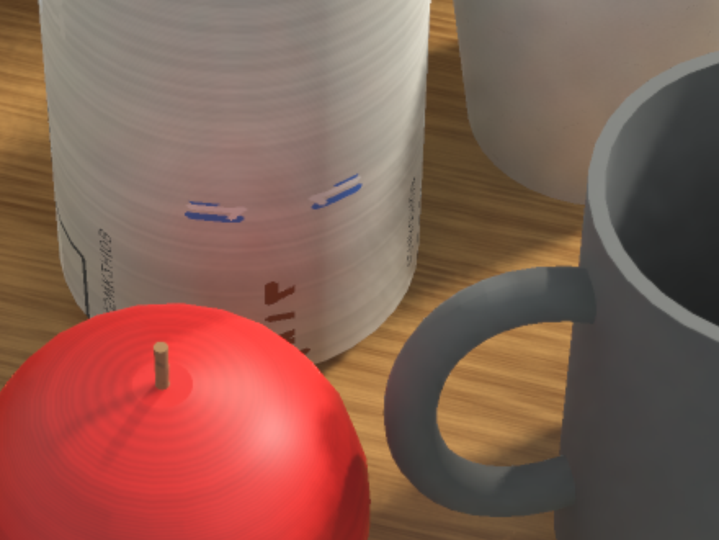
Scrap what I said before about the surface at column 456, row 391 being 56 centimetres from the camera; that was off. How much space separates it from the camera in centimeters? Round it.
63 centimetres.
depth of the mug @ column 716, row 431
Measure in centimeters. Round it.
53 centimetres.
